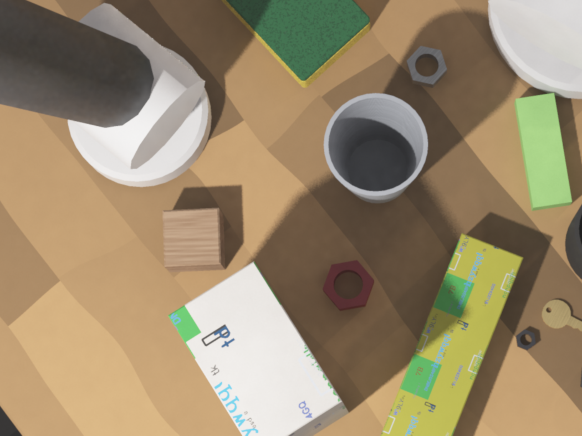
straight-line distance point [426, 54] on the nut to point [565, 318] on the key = 0.21 meters
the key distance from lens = 1.54 meters
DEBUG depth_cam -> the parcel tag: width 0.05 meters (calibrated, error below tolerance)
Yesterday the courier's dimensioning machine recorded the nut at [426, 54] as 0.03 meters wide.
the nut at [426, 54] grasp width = 0.03 meters
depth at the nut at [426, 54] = 1.64 meters
